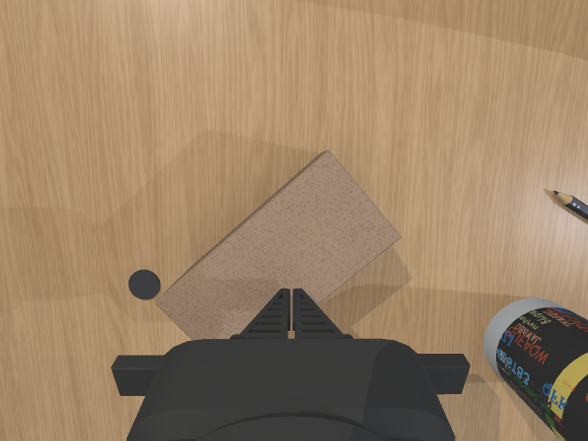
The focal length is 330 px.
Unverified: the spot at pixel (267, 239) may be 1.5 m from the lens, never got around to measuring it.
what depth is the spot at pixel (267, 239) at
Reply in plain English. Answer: It's roughly 0.159 m from the lens.
